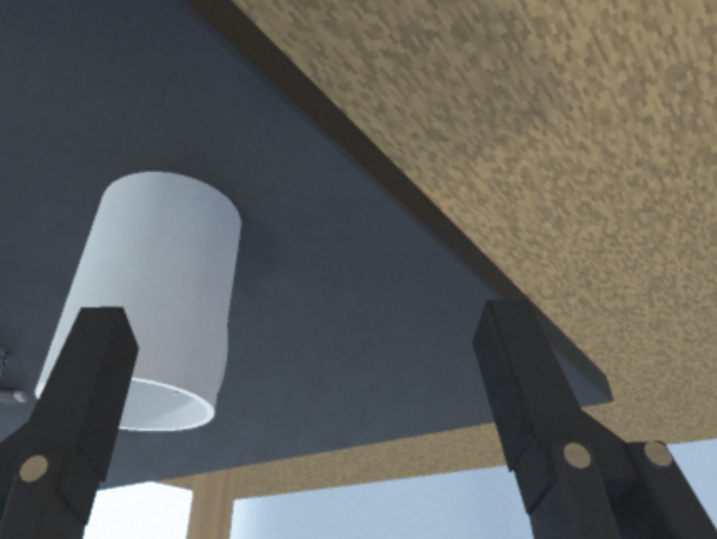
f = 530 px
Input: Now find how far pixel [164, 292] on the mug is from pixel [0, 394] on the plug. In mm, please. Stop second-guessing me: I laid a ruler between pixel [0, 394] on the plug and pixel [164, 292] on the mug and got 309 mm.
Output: 309 mm.
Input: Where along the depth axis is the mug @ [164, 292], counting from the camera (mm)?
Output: 169 mm.
